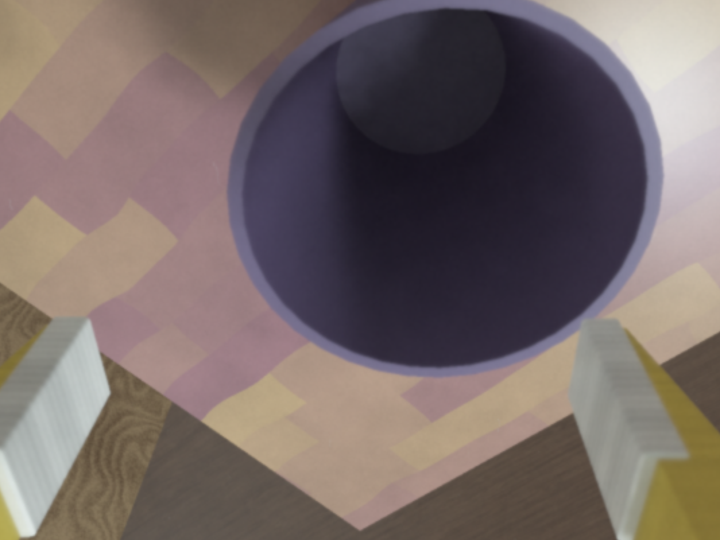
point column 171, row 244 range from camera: 0.255 m
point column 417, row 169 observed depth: 0.22 m
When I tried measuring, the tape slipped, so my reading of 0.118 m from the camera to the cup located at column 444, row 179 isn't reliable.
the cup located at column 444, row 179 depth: 0.213 m
